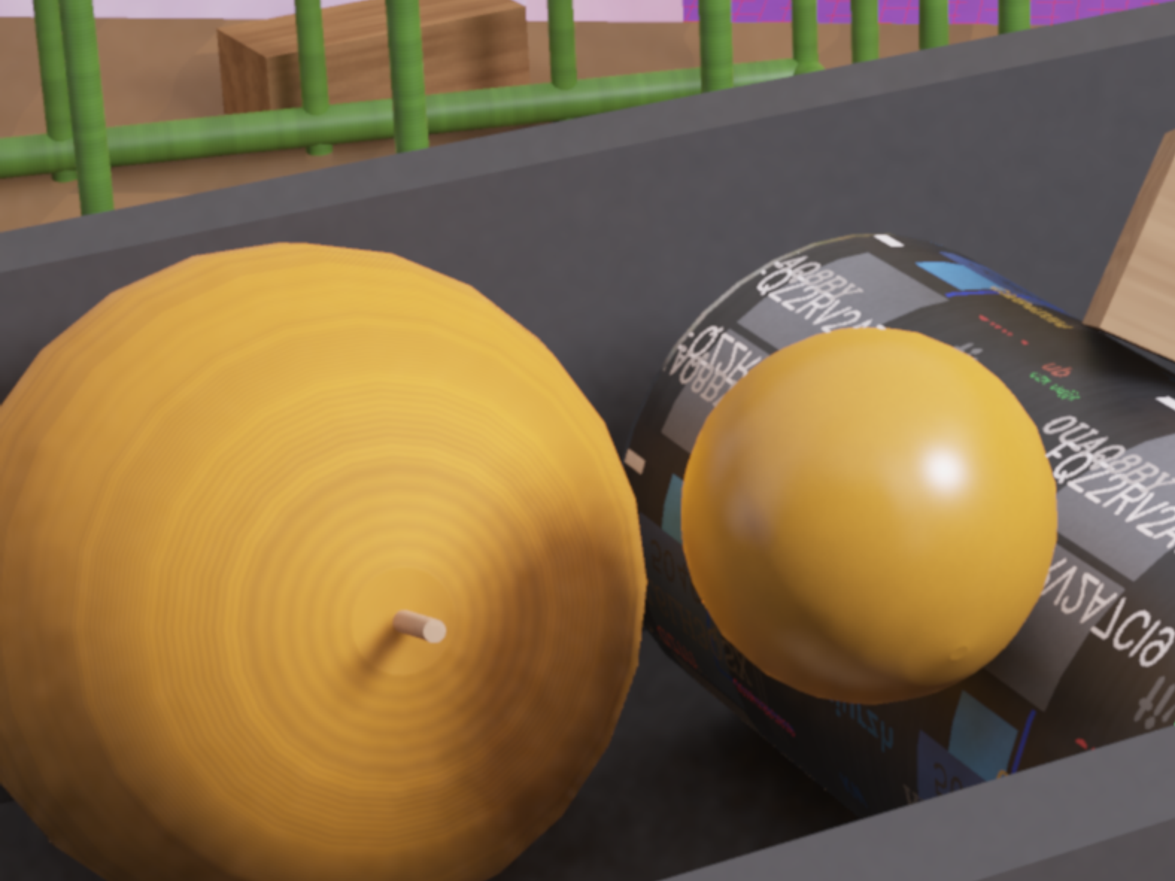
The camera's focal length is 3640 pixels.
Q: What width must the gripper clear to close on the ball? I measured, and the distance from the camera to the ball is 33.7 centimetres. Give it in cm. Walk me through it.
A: Depth = 33.7 cm, as given
Endpoints: (682, 516), (1056, 516)
Span in pixels = 1056 - 682 = 374 px
Real span = depth · span in pixels / focal length = 33.7 · 374 / 3640 = 3.5 cm
